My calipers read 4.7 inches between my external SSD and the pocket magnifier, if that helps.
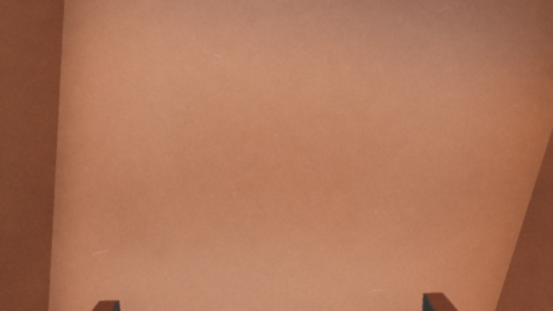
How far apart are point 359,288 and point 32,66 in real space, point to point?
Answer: Looks like 6 inches.
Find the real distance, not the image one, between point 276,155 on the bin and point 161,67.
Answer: It's about 2.2 inches.
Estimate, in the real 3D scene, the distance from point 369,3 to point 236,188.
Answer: I'd say 3.4 inches.
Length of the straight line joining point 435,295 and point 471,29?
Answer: I'd say 3.8 inches.
